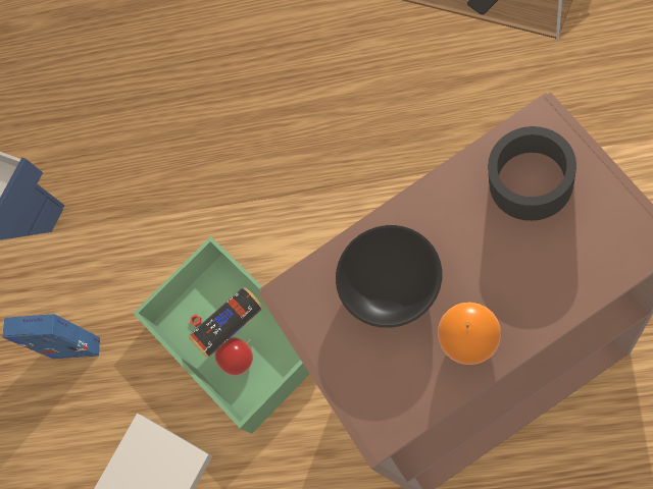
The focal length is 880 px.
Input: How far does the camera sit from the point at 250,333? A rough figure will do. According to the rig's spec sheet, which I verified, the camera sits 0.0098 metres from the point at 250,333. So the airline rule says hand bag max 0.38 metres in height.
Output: About 1.62 metres, going by the photo. Is 0.0098 metres a typo?
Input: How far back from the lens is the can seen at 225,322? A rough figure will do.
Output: 1.53 metres
